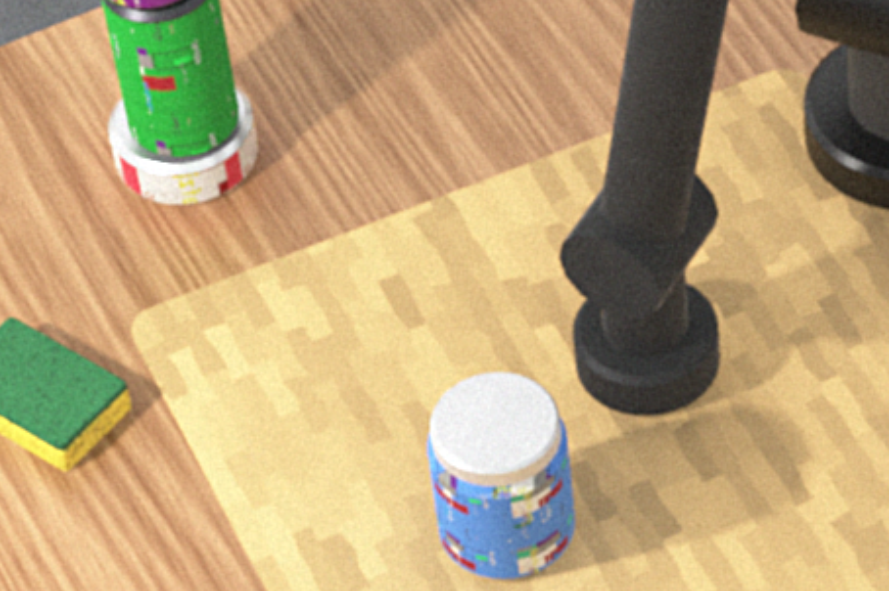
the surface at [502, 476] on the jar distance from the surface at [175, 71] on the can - 1.1 feet.
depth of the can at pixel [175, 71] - 7.5 feet.
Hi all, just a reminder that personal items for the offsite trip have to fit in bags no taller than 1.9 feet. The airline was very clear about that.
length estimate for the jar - 0.4 feet.
